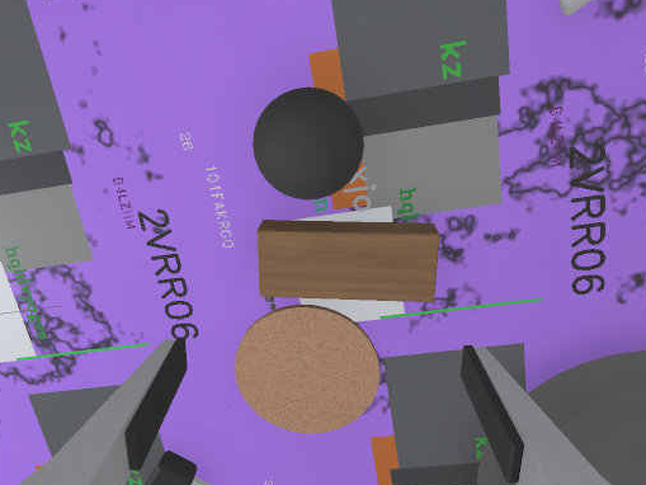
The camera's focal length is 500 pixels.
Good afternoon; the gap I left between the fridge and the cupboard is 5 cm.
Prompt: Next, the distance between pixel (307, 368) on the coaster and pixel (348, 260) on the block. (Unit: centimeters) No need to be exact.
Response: 9

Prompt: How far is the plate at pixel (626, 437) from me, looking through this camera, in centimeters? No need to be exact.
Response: 33

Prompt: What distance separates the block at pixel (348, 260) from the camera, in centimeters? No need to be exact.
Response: 28

